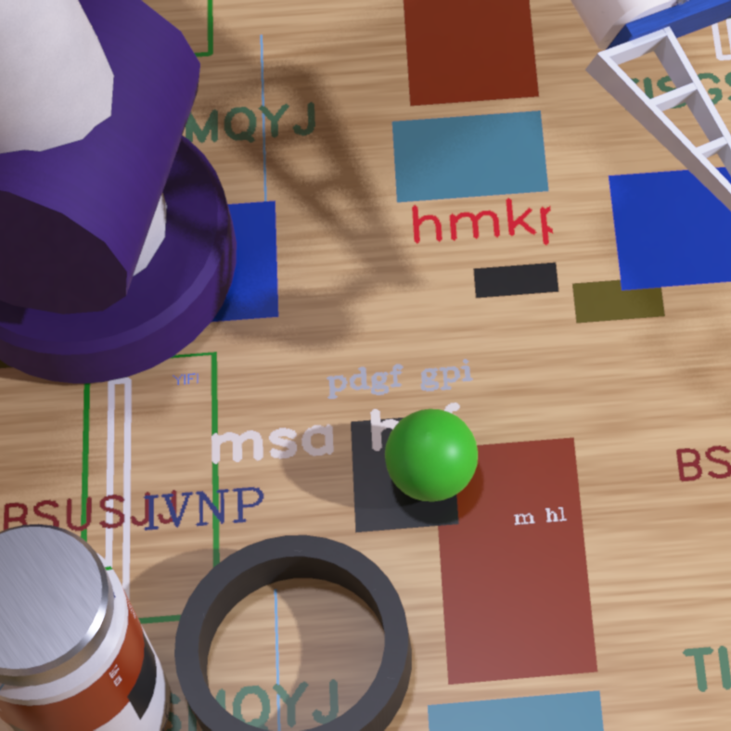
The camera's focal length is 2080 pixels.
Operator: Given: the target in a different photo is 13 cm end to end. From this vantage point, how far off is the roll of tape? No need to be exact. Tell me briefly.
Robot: About 88 cm from the camera.
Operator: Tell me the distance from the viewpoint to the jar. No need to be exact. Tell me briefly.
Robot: 74 cm or so.
